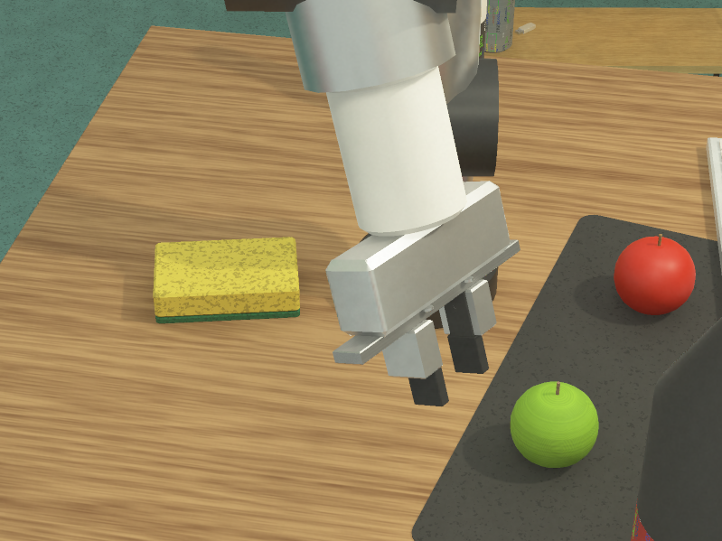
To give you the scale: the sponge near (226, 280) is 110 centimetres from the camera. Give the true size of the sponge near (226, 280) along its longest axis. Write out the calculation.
Depth = 110.0 cm (from the question)
Edge pixels: (154, 283), (297, 277)
Size in the image = √((297 − 154)² + (283 − 277)²) = 143 px
Focal length ≈ 1550 px
Physical size = depth × size in the image / focal length = 110.0 × 143 / 1550 = 10.1 cm
